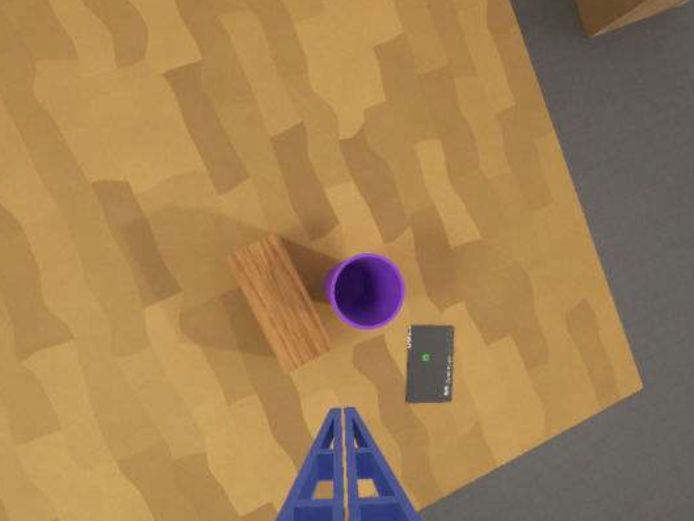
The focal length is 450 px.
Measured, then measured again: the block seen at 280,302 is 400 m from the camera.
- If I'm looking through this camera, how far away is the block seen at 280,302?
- 400 m can't be right. It looks like about 397mm.
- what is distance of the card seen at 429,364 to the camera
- About 494mm.
